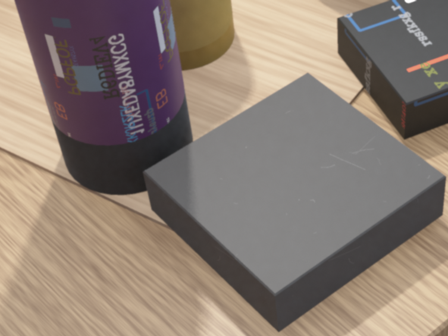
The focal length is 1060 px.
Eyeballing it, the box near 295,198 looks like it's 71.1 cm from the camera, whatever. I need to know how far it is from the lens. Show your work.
Physical size ≈ 12.1 cm
Opposite edges: (201, 258), (382, 129)
Apparent size = √((382 - 201)² + (258 - 129)²) = 222 px
Distance from the camera = focal length × physical size / apparent size = 1060 × 12.1 / 222 = 57.8 cm
